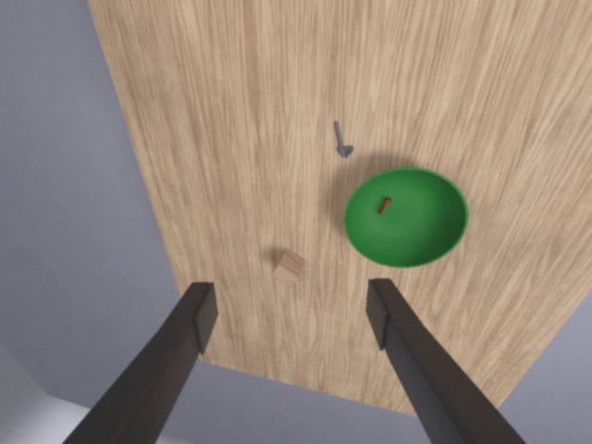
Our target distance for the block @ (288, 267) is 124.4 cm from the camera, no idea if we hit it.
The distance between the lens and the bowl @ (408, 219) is 39.9 cm.
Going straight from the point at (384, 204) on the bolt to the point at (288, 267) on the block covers 18.3 cm.
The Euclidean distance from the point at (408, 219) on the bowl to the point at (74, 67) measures 178.3 cm.
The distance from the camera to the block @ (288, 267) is 45.2 cm.
